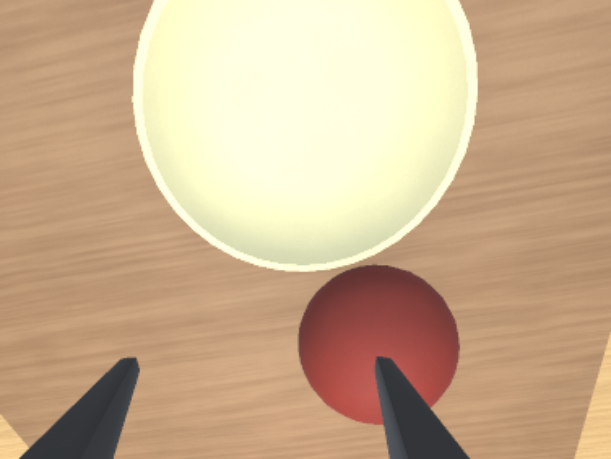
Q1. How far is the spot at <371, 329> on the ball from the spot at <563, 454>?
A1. It's about 21.8 centimeters.

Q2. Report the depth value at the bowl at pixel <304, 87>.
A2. 16.2 centimeters, roughly.

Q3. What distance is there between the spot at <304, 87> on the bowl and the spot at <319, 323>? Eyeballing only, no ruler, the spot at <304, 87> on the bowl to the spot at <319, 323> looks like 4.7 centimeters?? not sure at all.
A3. Roughly 8.7 centimeters.

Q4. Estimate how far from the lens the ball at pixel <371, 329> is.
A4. Close to 14.8 centimeters.

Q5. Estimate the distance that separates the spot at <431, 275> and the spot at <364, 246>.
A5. Roughly 5.1 centimeters.

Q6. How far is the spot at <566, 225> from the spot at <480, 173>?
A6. Looks like 5 centimeters.

